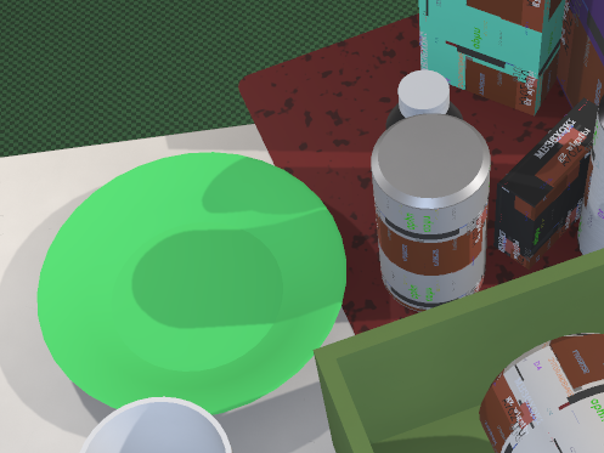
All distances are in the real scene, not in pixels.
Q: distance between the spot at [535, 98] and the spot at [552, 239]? 4.2 inches
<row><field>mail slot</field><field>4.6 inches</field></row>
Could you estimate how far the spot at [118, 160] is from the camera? 33.2 inches
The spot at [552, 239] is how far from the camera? 29.9 inches
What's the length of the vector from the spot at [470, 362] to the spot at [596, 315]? 2.9 inches
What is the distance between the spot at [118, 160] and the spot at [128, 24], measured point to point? 56.2 inches
